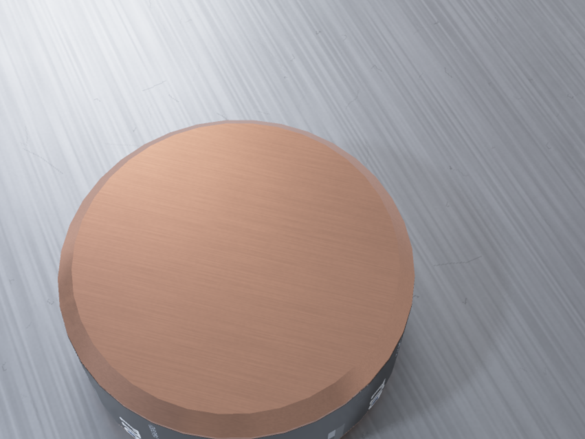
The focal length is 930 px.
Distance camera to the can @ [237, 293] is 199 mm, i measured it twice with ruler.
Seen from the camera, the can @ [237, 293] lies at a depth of 199 mm.
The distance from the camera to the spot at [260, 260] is 203 mm.
